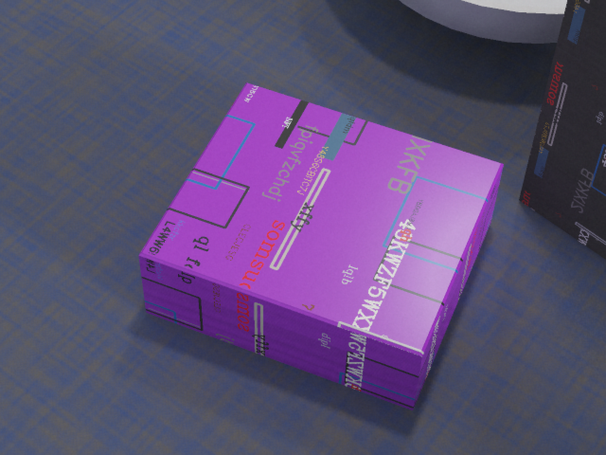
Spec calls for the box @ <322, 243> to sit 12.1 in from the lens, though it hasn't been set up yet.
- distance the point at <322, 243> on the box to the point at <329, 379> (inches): 1.6
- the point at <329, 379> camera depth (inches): 14.5
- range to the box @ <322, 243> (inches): 14.3
